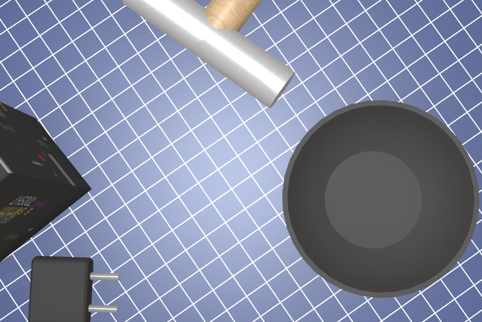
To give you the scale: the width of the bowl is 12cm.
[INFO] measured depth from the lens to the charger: 52cm
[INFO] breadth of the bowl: 12cm
